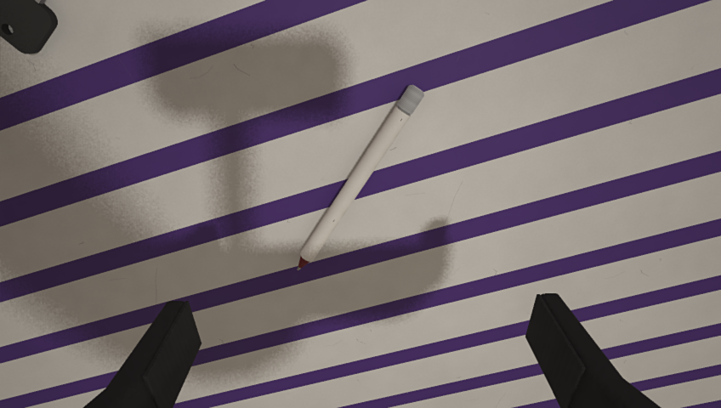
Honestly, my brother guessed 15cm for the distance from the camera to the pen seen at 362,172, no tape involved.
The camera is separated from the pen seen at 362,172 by 16.7cm.
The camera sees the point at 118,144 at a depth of 16.6cm.
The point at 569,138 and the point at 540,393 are 17.9cm apart.
